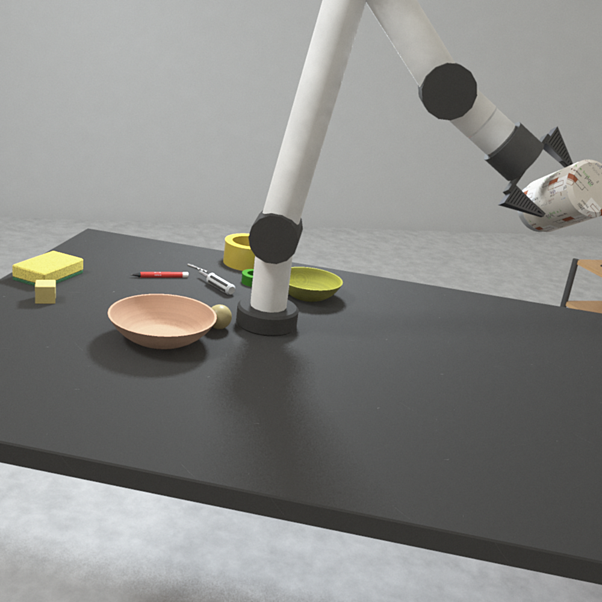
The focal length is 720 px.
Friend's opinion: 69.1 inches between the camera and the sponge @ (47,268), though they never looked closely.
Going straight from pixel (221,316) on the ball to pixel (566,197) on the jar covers 21.6 inches.
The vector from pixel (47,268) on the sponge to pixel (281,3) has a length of 132.7 inches.
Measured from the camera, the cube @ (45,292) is 46.4 inches away.
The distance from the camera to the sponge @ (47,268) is 49.6 inches.
